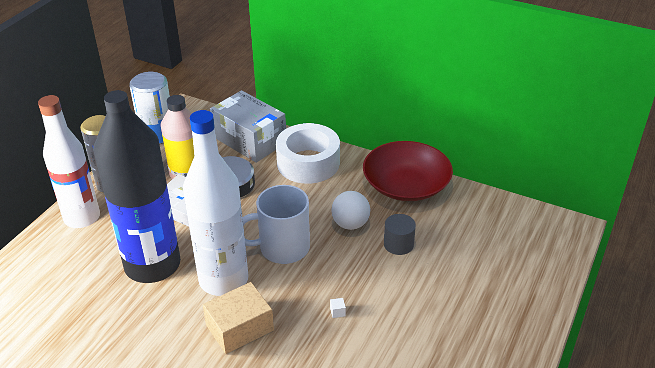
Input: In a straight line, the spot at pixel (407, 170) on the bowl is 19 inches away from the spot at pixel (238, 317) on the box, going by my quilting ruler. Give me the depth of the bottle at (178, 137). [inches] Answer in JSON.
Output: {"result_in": 54.2}
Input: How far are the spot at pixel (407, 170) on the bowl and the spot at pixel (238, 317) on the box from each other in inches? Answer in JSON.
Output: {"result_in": 19}
